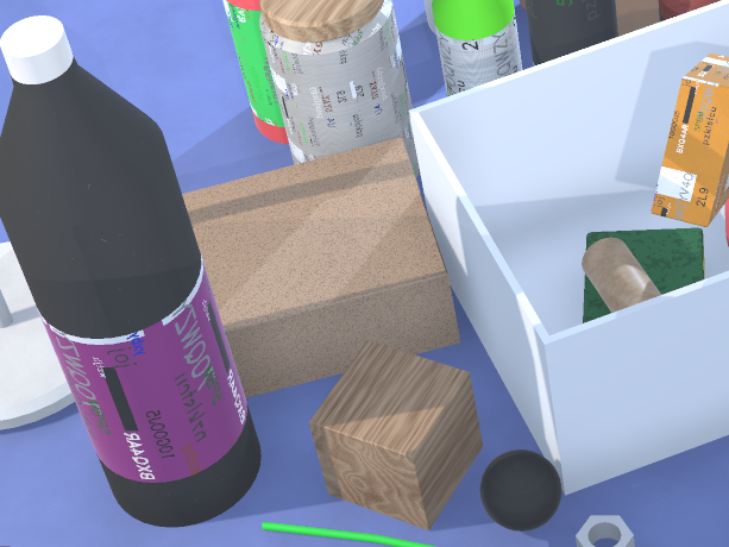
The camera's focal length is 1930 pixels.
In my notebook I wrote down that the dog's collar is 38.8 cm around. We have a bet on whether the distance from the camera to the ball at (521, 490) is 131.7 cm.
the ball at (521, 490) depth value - 99.4 cm
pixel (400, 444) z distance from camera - 99.6 cm
